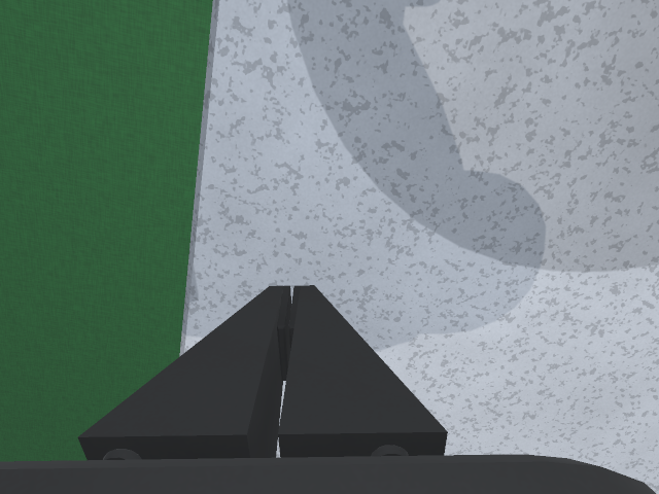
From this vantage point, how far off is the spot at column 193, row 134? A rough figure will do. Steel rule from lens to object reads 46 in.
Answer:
46 in
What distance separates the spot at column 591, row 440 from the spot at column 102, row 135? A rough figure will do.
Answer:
50 in
